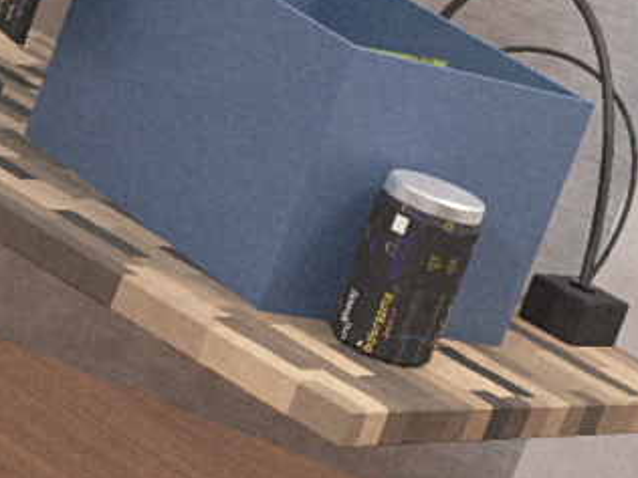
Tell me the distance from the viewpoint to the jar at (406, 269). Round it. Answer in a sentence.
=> That's 2.2 m.
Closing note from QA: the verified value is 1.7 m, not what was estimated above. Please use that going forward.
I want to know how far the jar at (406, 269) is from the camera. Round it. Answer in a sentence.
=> The answer is 1.7 m.
